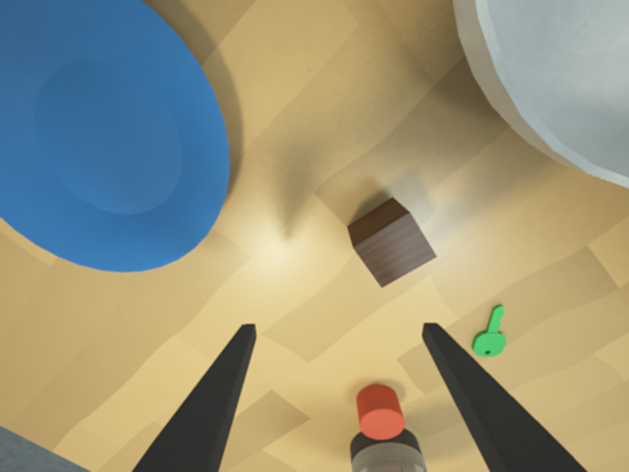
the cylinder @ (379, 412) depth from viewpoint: 0.201 m
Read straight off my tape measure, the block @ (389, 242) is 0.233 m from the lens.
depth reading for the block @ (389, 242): 0.233 m
